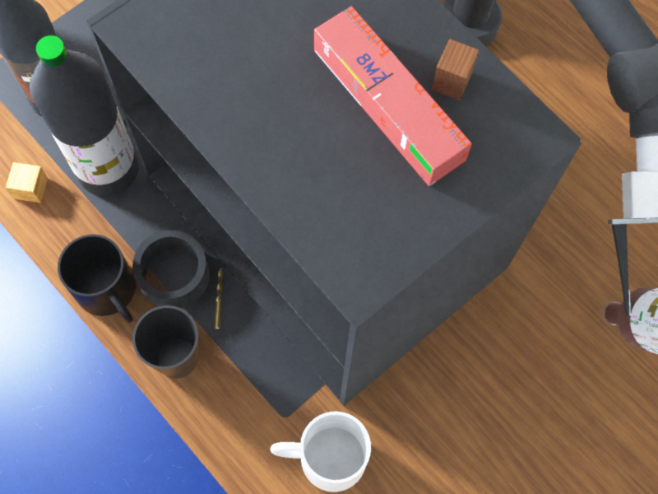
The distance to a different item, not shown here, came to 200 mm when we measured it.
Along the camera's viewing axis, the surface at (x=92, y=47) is 1397 mm out.
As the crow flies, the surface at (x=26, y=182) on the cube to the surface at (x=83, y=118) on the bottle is 217 mm.
